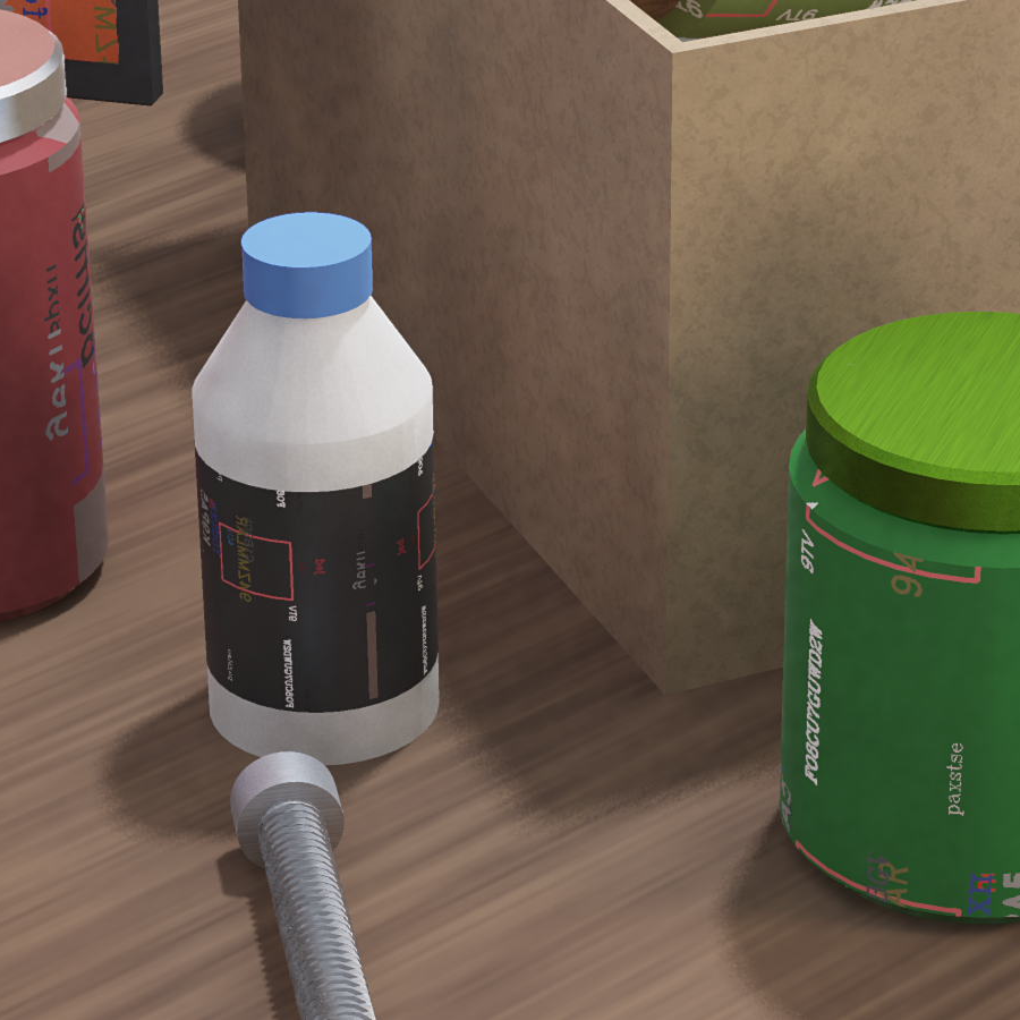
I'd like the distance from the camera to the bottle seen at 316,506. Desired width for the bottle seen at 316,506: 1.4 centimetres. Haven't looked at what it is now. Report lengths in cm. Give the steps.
Real span ~ 5.6 cm
Edges: (197, 492), (435, 485)
Span in the image = sqrt((435 - 197)**2 + (492 - 485)**2) = 238 px
Focal length ~ 3870 px
Distance from the camera = focal length * real span / span in the image = 3870 * 5.6 / 238 = 91.1 cm
